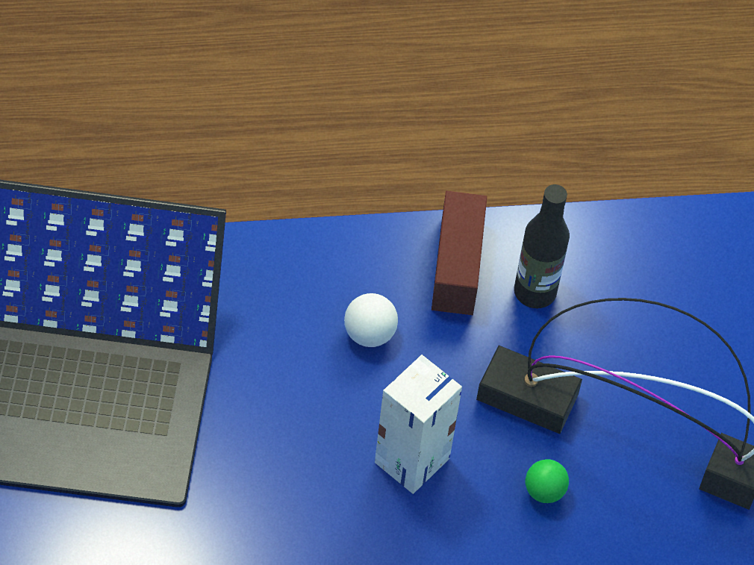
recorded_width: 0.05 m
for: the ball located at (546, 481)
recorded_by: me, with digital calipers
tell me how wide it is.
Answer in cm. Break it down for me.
True size = 5.0 cm (your figure)
There's nothing to calculate: the width is 5.0 cm.
